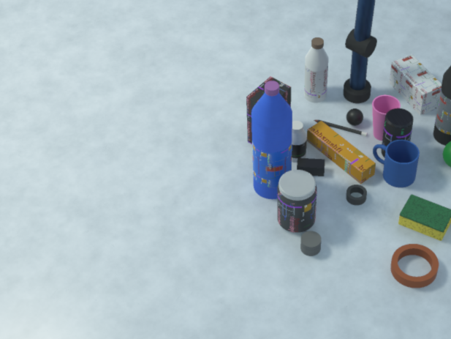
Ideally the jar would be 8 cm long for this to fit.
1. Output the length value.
Roughly 14 cm.
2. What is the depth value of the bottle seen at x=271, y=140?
I'd say 204 cm.
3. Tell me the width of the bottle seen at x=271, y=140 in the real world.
Looks like 9 cm.
